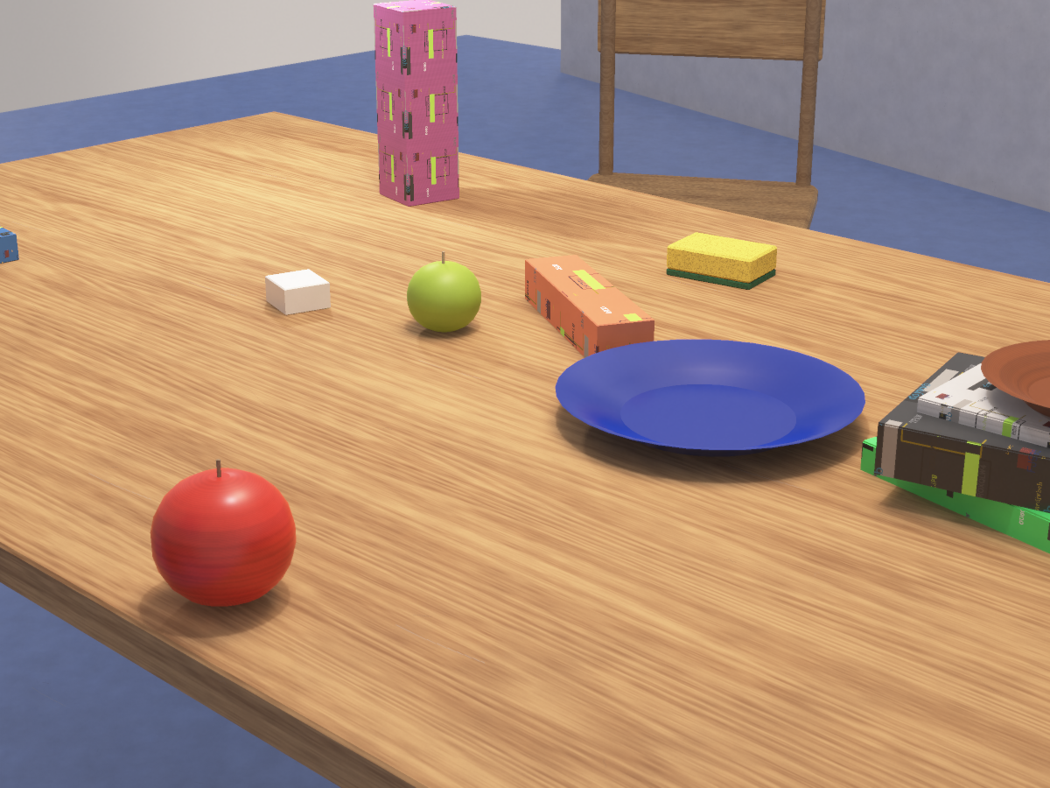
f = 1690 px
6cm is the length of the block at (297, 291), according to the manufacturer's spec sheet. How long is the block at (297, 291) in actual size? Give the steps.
Physical span = 6.0 cm (your figure)
Answer: 6.0 cm
